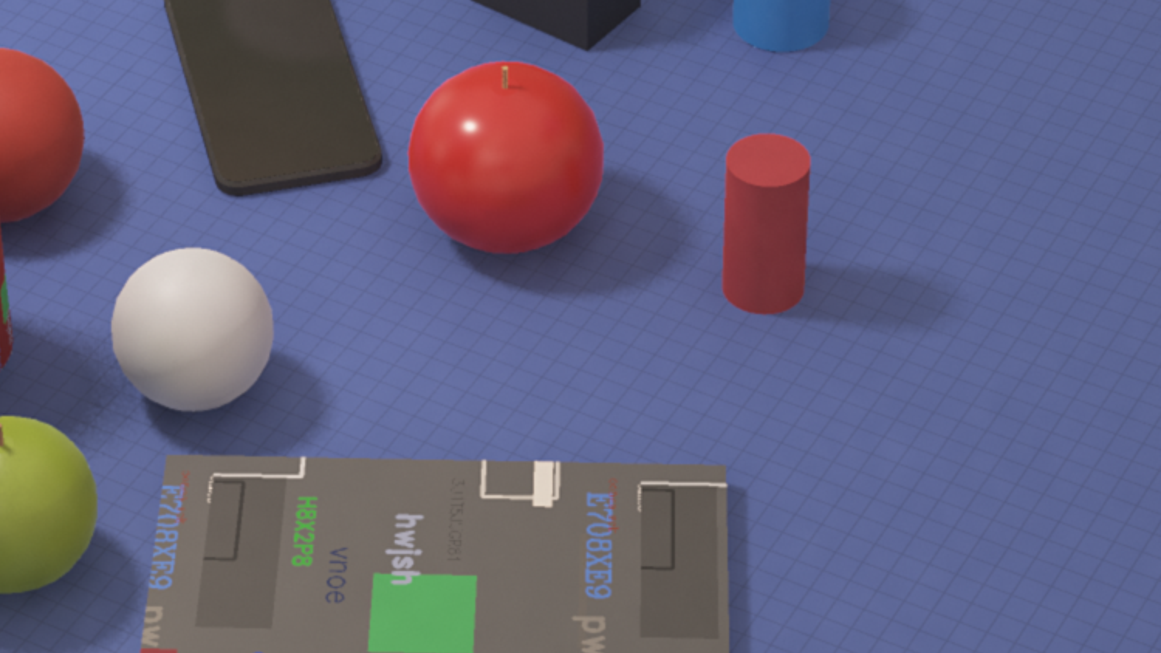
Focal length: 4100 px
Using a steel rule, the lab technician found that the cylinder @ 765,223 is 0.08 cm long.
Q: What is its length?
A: That 0.08 cm doesn't fit this picture. I'd estimate 0.08m.
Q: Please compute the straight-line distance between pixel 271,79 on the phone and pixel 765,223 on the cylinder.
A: 0.26m
